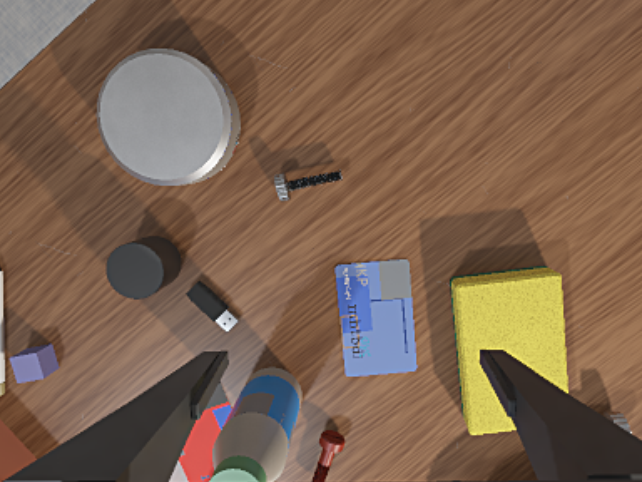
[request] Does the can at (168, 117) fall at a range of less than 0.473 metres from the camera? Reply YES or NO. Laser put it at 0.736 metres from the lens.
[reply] NO
